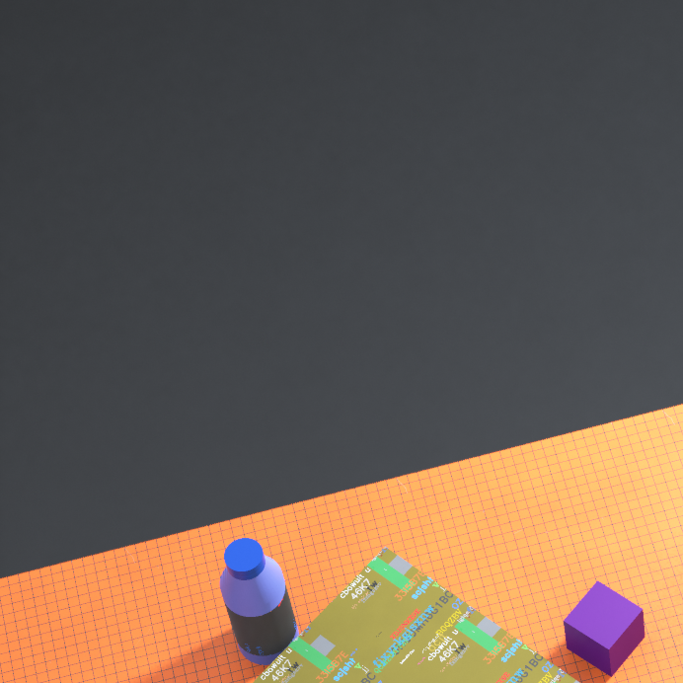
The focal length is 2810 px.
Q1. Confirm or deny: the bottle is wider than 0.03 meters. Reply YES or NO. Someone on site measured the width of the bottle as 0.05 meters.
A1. YES

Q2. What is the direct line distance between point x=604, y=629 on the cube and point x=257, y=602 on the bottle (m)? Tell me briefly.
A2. Straight line: 0.28 meters.

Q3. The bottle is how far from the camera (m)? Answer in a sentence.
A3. The camera is 2.23 meters from the bottle.

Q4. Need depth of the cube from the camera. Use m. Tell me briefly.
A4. 2.26 meters.

